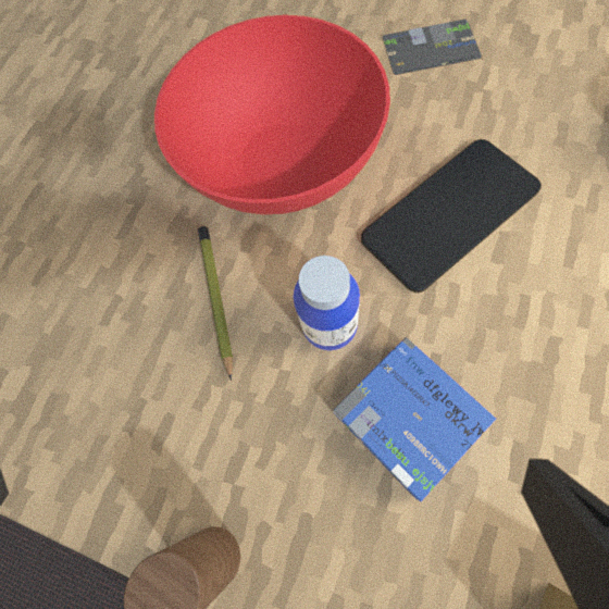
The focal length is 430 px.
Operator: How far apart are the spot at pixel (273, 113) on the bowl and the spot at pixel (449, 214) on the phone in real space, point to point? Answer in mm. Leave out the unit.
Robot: 190
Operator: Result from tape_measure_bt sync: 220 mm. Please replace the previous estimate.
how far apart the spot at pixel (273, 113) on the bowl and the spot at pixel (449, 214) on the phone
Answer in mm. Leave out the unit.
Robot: 220
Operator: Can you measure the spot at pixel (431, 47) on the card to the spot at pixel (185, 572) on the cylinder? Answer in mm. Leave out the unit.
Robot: 551
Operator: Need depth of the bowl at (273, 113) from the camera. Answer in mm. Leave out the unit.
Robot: 471
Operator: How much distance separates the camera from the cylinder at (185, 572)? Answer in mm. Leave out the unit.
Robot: 246
